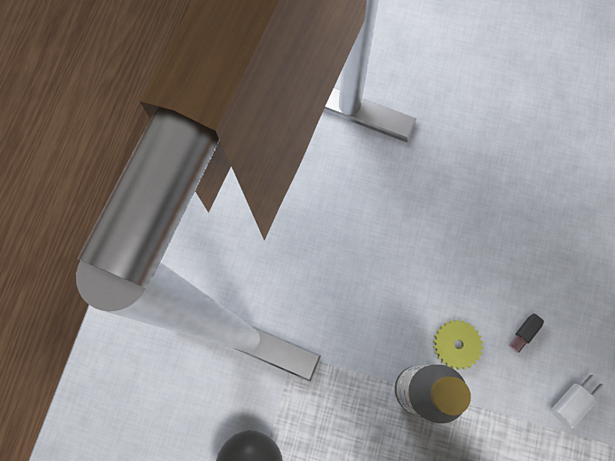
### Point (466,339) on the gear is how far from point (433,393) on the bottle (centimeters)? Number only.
16.9

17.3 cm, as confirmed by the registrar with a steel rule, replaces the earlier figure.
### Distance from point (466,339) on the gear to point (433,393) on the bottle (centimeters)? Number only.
17.3

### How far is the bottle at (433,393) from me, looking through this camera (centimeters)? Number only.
47.3

